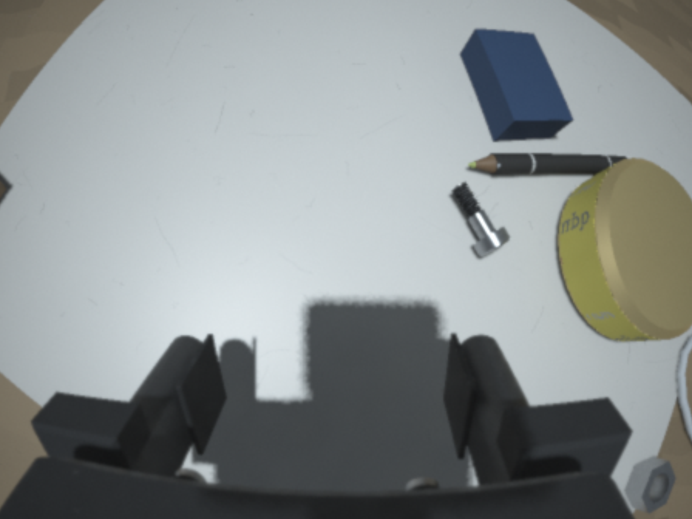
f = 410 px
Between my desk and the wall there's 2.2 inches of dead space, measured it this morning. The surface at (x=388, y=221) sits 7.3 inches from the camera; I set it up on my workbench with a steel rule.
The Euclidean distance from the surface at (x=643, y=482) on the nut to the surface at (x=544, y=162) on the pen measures 7.4 inches.
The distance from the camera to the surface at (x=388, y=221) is 7.3 inches.
